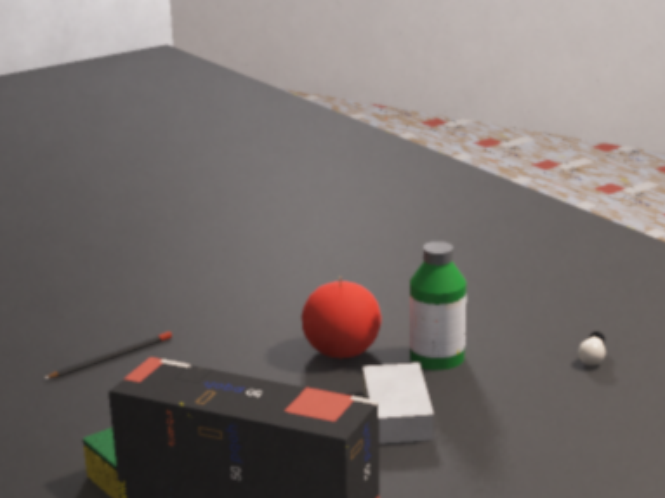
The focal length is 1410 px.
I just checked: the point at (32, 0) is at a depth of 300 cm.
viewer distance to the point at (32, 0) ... 300 cm
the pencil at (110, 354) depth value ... 180 cm
